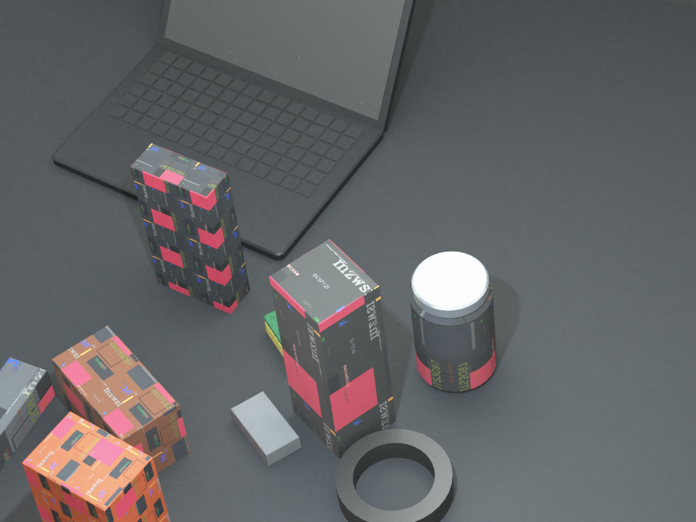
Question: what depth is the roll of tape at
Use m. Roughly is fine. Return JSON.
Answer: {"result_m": 2}

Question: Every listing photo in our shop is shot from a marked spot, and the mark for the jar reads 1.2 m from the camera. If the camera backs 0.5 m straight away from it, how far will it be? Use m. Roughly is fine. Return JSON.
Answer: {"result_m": 1.7}

